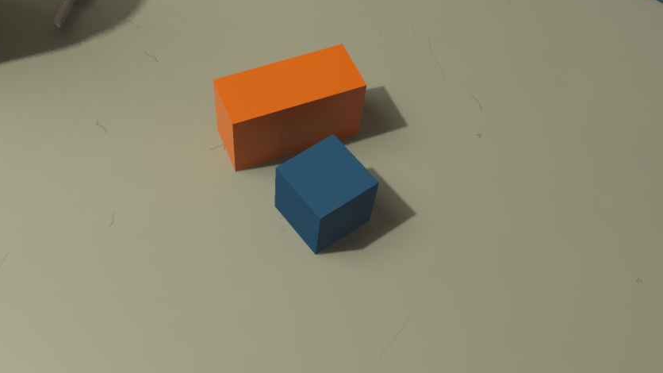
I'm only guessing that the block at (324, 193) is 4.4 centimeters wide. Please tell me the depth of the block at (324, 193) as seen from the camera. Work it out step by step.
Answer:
Actual size ≈ 3.2 cm
Edge pixels: (289, 222), (359, 163)
Size in pixels = √((359 − 289)² + (222 − 163)²) = 92 px
Focal length ≈ 710 px
Depth = focal length × actual size / size in pixels = 710 × 3.2 / 92 = 24.7 cm
